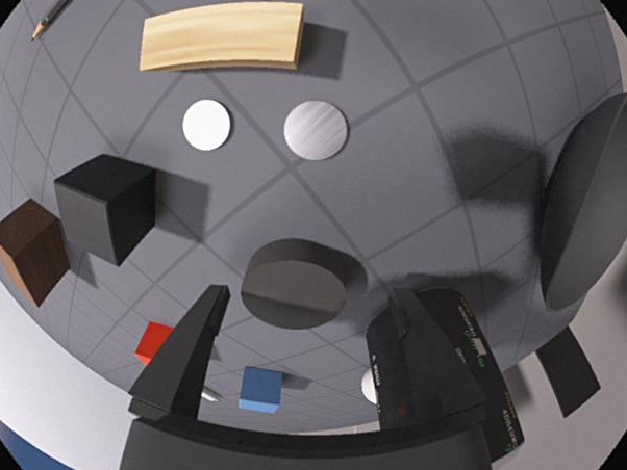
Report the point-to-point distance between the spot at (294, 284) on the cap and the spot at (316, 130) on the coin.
Around 6.3 cm.
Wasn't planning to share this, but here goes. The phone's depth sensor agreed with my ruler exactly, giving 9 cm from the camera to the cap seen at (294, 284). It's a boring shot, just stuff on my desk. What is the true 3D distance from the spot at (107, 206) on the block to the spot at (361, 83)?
I get 8.9 cm.
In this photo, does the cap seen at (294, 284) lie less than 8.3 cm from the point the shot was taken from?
No
